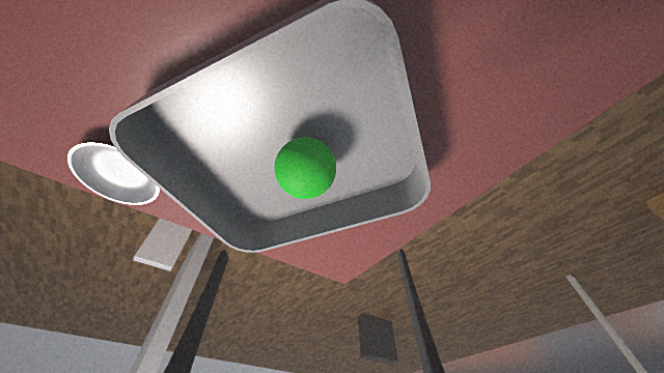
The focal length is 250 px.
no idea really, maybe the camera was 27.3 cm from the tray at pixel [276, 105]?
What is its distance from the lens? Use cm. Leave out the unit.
22.5
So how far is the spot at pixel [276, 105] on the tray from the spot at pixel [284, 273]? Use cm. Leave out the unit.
213.5
